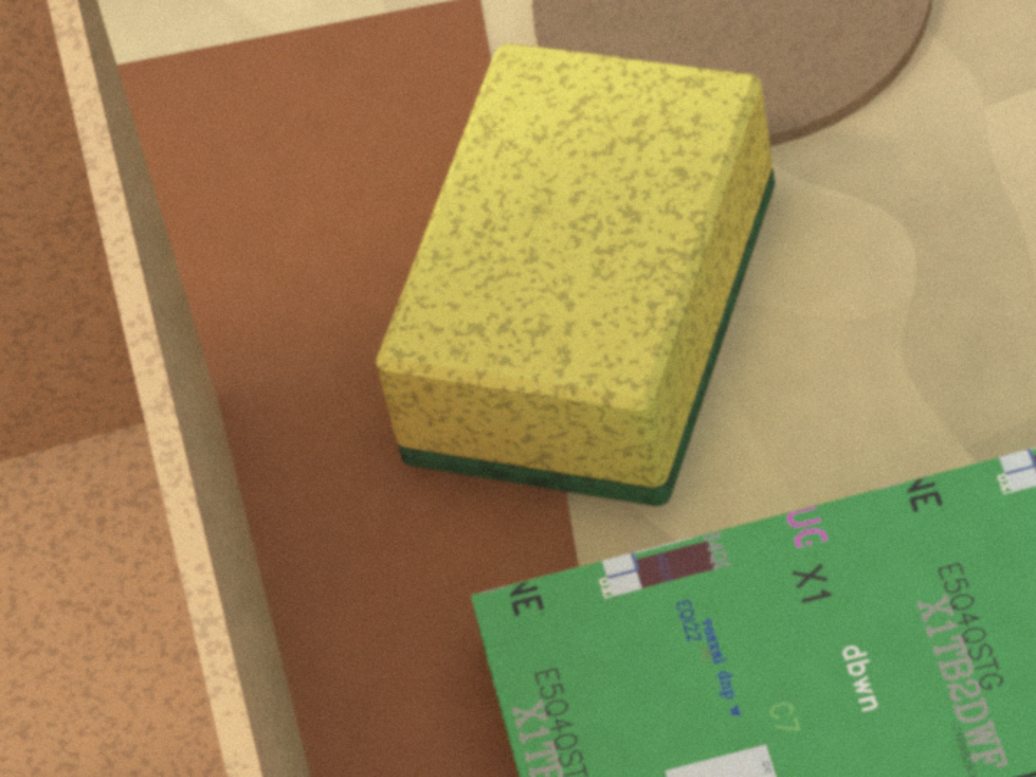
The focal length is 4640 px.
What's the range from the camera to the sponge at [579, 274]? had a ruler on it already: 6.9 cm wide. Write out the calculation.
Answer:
Actual size ≈ 6.9 cm (given)
Edges: (430, 220), (730, 320)
Size in the image = √((730 - 430)² + (320 - 220)²) = 316 px
Distance from the camera = focal length · actual size / size in the image = 4640 · 6.9 / 316 = 101.3 cm
